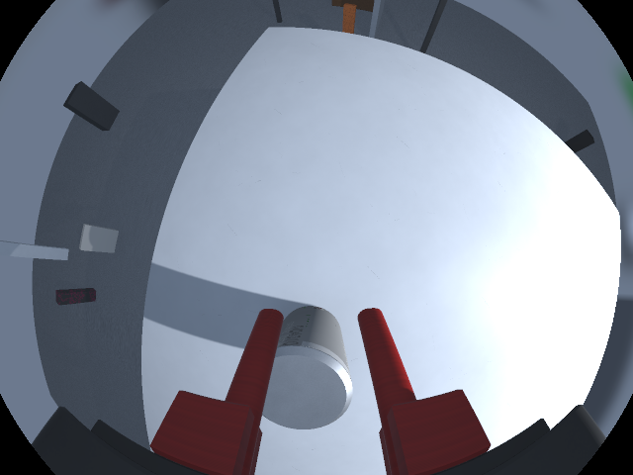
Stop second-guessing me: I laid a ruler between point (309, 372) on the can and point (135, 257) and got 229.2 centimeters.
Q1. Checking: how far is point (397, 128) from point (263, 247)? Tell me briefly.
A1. Straight-line distance, point (397, 128) to point (263, 247): 30.2 centimeters.

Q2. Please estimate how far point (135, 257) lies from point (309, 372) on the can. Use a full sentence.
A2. The segment joining point (309, 372) on the can and point (135, 257) has a length of 229.2 centimeters.

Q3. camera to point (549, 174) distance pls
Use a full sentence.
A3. In camera coordinates, point (549, 174) has a depth of 31 centimeters.

